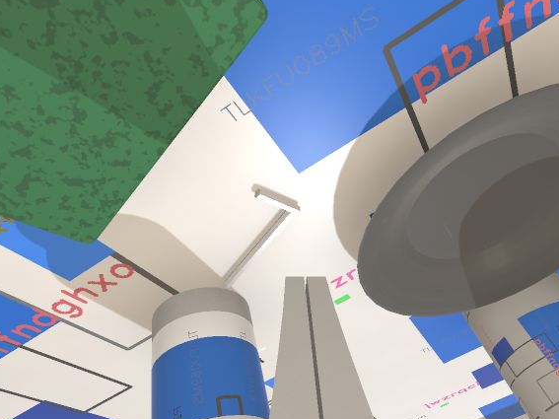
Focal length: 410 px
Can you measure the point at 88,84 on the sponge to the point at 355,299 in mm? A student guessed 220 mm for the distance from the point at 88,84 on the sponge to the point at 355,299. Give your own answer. 195
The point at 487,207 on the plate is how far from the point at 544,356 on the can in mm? 92
